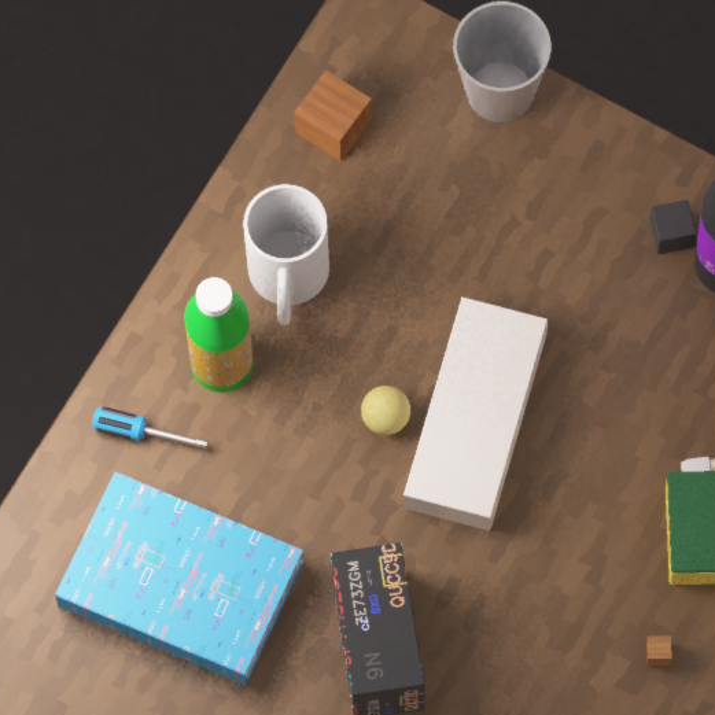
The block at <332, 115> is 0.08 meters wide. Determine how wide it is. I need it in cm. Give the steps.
Actual size ≈ 8.0 cm (given)
So the width is 8.0 cm.
